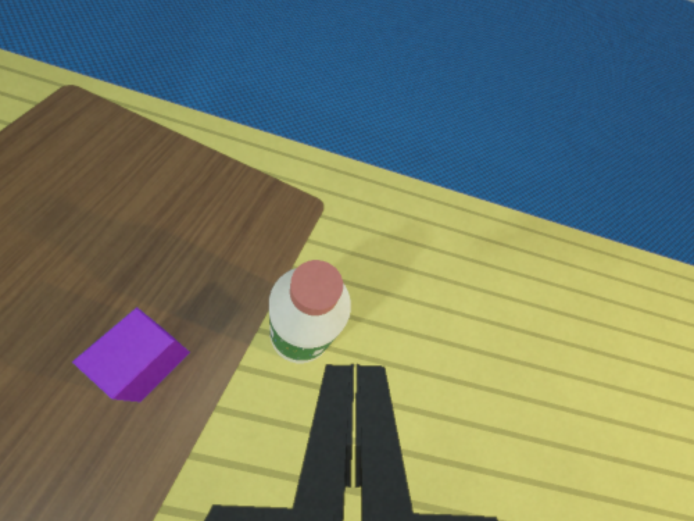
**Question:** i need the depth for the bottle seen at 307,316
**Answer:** 19.1cm

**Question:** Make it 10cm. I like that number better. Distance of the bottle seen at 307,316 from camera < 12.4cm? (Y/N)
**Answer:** N

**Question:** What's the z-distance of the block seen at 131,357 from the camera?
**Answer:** 20.9cm

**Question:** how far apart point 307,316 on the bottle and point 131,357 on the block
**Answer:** 12.1cm

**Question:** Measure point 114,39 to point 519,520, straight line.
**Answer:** 214.9cm

